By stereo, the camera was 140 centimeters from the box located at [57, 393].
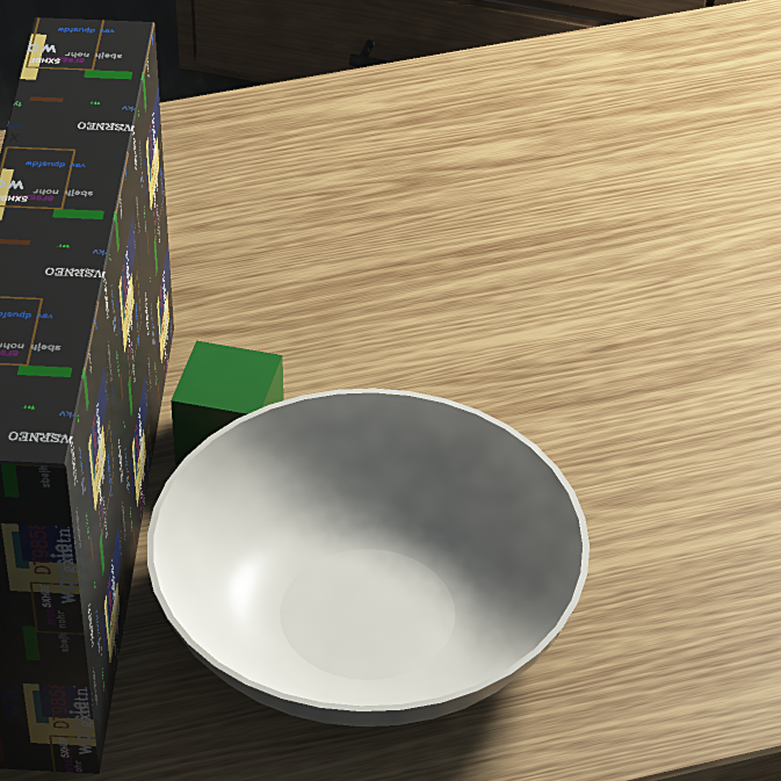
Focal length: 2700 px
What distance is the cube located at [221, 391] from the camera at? around 168.2 centimeters
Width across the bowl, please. around 25.5 centimeters
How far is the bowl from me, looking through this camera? around 165.5 centimeters
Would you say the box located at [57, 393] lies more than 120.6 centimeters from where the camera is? yep
